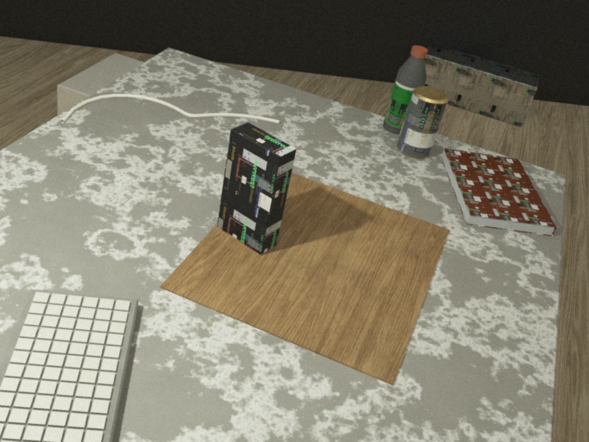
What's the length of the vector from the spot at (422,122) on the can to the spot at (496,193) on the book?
184 millimeters.

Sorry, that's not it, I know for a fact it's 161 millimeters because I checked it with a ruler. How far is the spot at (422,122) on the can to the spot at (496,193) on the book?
161 millimeters.

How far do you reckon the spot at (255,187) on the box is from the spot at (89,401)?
316 millimeters.

